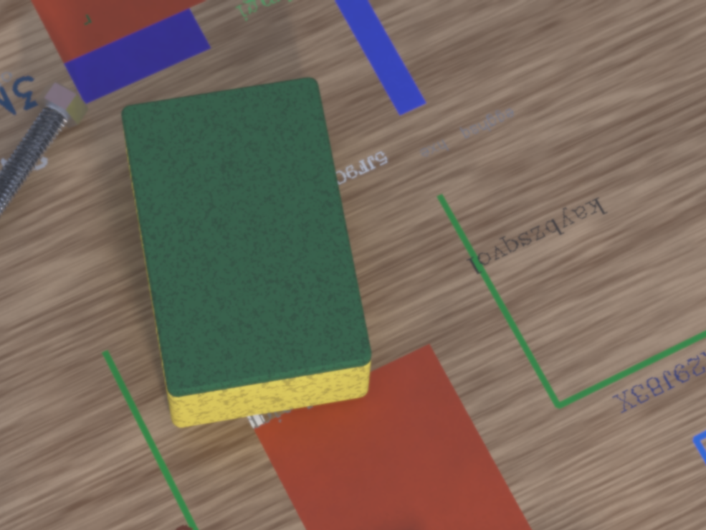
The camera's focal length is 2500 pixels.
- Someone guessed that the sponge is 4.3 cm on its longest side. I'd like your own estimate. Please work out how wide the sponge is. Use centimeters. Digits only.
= 6.9
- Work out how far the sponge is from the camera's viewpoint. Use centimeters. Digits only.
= 84.2
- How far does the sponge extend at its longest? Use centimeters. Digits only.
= 11.2
